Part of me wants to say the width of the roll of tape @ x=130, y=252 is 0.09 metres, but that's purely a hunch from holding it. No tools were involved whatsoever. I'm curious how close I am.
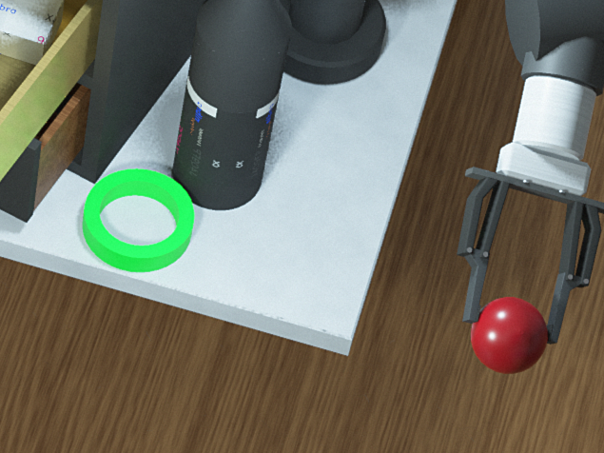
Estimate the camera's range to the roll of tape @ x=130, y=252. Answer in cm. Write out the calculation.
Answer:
True size ≈ 10.4 cm
Edges: (84, 213), (192, 227)
Size in pixels = √((192 - 84)² + (227 - 213)²) = 109 px
Focal length ≈ 3500 px
Depth = focal length × true size / size in pixels = 3500 × 10.4 / 109 = 333.9 cm
